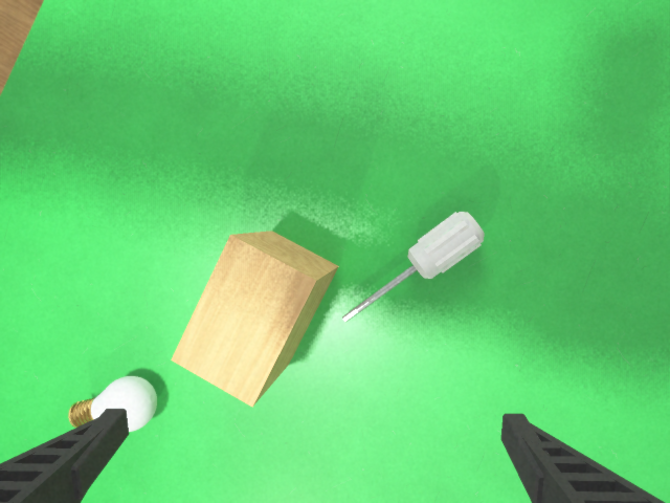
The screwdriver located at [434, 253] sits 27 cm from the camera.
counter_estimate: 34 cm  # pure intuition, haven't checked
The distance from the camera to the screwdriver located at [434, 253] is 27 cm.
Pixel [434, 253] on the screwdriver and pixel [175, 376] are 19 cm apart.
